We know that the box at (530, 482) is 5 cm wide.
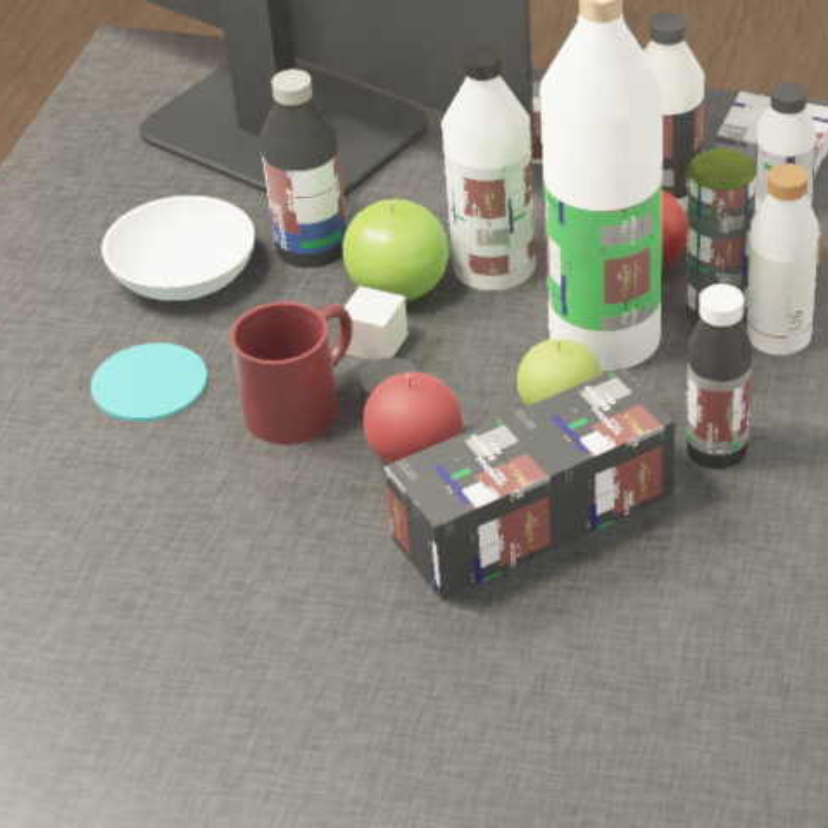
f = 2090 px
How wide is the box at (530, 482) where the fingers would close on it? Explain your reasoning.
Physical size = 5.0 cm (as stated)
So the width is 5.0 cm.
